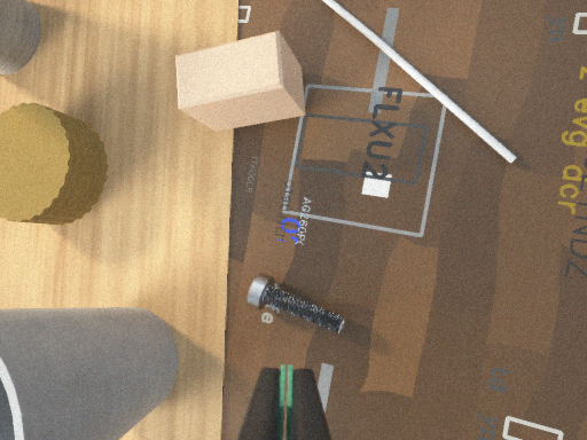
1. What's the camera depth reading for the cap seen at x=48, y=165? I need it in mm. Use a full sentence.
The cap seen at x=48, y=165 is at a depth of 194 mm.
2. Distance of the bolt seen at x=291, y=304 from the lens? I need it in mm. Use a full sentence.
The bolt seen at x=291, y=304 has a depth from the camera of 171 mm.
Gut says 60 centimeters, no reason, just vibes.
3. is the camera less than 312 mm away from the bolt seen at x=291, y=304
yes
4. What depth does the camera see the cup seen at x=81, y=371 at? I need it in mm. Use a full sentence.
The camera is separated from the cup seen at x=81, y=371 by 132 mm.
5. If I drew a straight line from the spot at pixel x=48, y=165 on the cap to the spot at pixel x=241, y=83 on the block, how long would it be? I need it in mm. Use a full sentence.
The 3D distance between the spot at pixel x=48, y=165 on the cap and the spot at pixel x=241, y=83 on the block comes to 106 mm.
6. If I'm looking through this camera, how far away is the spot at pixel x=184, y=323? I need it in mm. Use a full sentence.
The depth at the spot at pixel x=184, y=323 is 195 mm.
